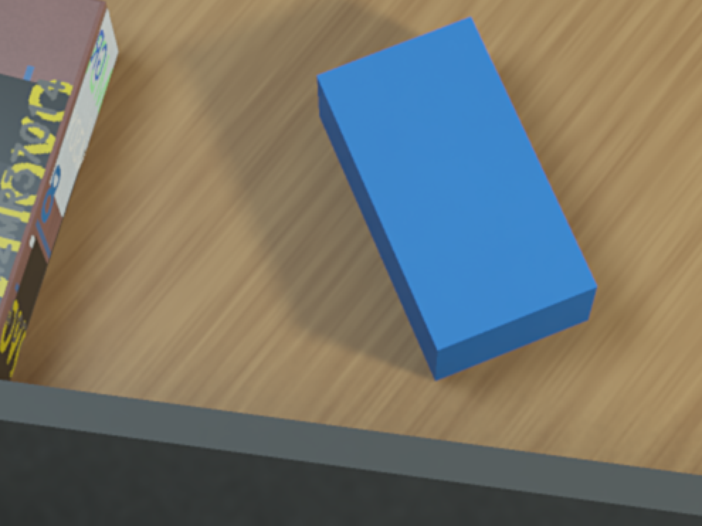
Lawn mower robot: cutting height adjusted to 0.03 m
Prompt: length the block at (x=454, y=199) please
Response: 0.071 m

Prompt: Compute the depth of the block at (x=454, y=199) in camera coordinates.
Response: 0.533 m

